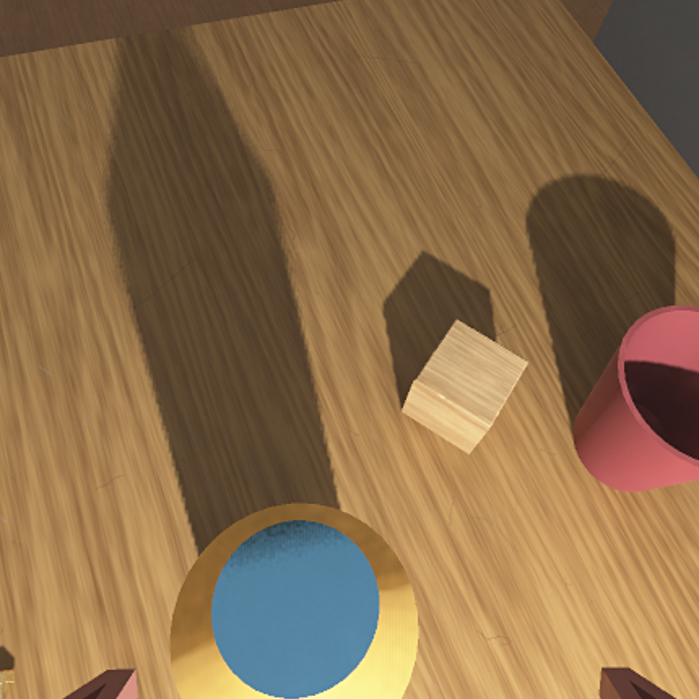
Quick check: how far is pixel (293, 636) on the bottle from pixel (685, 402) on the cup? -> 306 millimetres
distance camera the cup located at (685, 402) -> 343 millimetres
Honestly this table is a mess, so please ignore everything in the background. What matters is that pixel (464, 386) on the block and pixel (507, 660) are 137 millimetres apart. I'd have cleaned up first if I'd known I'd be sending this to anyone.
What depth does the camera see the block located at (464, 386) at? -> 320 millimetres
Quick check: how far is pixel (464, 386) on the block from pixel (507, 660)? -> 137 millimetres
